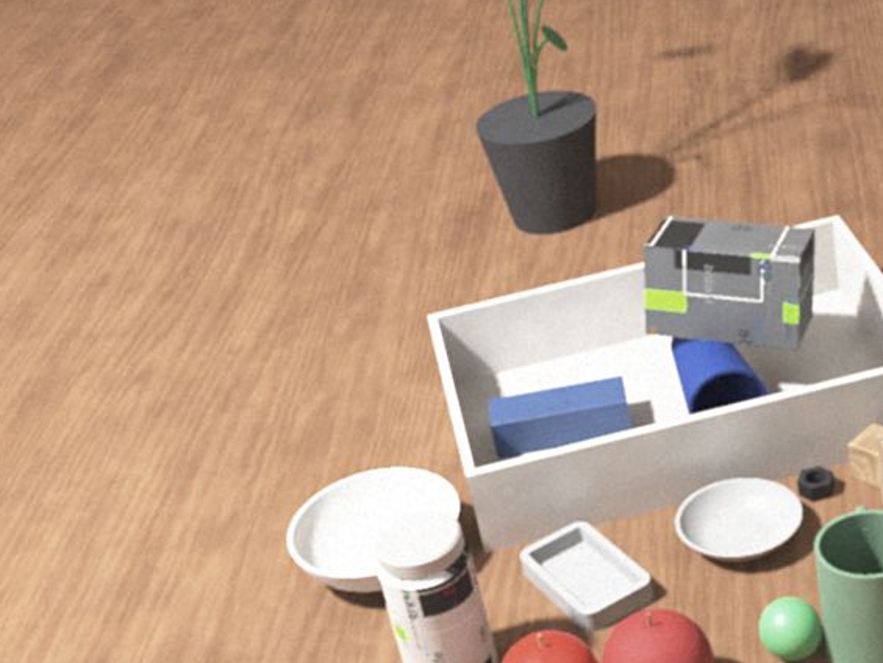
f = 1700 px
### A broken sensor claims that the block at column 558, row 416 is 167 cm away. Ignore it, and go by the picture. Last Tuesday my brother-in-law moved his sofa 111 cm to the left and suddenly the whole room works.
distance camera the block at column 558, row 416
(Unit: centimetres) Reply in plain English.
The z-distance from the camera to the block at column 558, row 416 is 142 cm.

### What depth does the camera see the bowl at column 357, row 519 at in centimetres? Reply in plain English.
In camera coordinates, the bowl at column 357, row 519 has a depth of 138 cm.

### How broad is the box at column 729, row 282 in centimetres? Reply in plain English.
The box at column 729, row 282 measures 14 cm across.

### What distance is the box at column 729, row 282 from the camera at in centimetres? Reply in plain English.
The distance between the lens and the box at column 729, row 282 is 139 cm.

